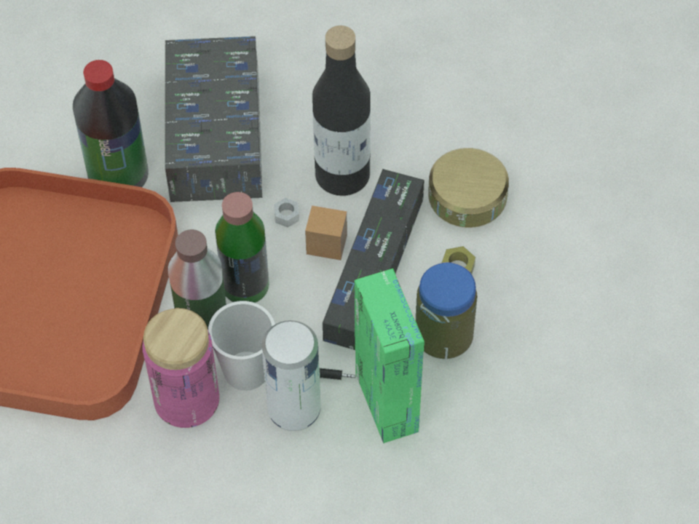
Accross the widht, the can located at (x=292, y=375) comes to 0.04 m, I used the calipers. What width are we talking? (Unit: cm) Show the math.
True span ≈ 4.0 cm (as stated)
There's nothing to calculate: the width is 4.0 cm.
